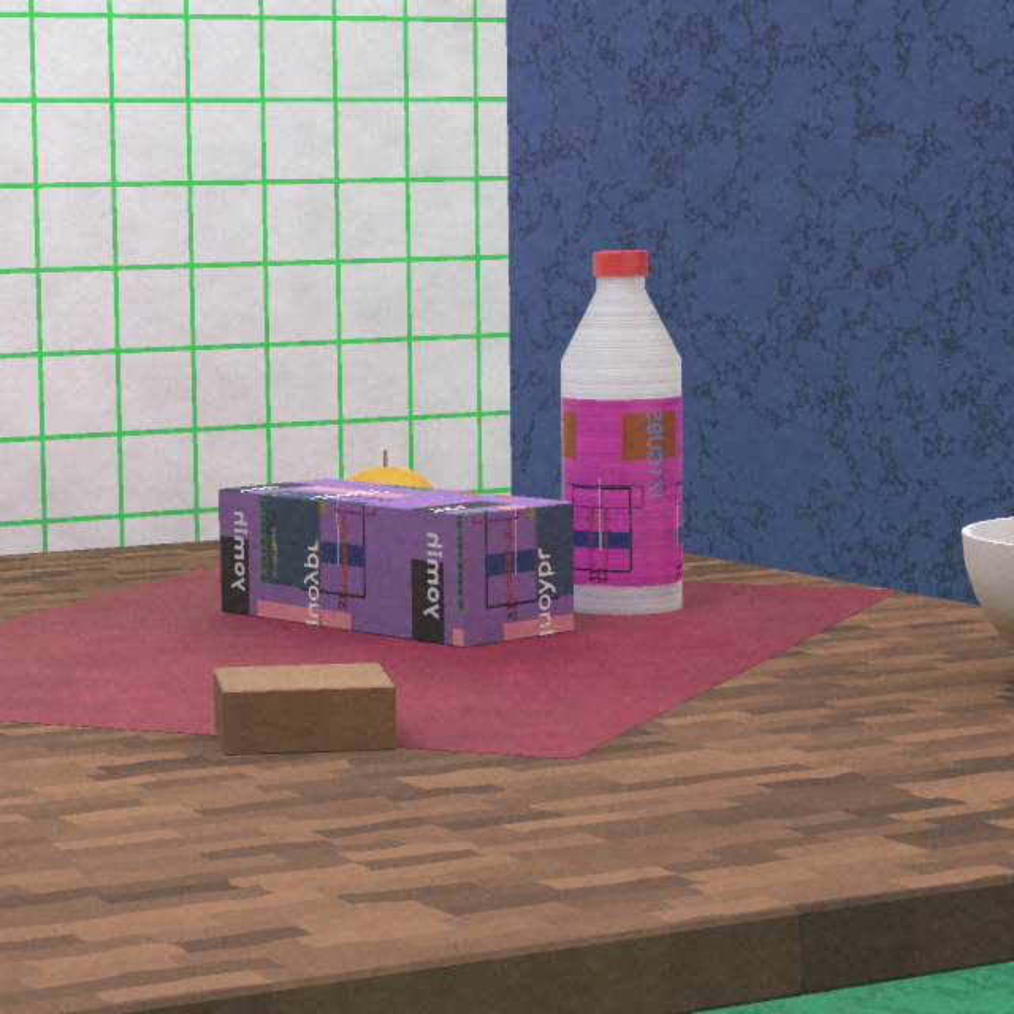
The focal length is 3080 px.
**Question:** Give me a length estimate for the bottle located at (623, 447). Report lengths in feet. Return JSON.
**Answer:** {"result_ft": 0.6}

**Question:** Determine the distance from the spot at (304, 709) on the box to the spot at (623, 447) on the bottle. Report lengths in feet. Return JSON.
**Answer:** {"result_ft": 1.4}

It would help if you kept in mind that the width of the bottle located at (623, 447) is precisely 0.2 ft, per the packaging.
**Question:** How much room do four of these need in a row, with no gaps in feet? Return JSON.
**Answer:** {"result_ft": 0.8}

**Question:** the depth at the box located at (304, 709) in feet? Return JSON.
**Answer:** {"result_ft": 4}

